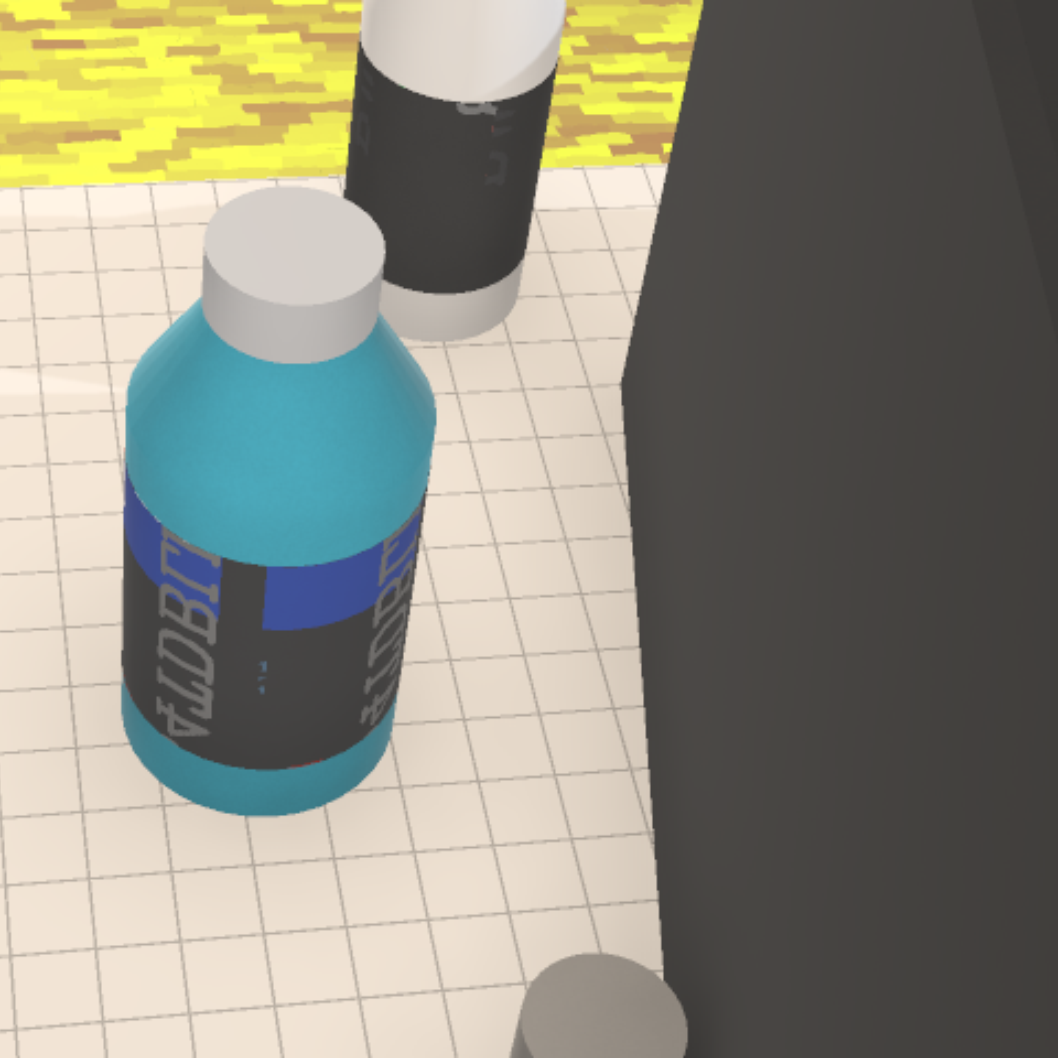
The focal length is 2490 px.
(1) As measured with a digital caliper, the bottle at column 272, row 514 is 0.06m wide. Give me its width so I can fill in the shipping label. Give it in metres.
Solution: 0.06m
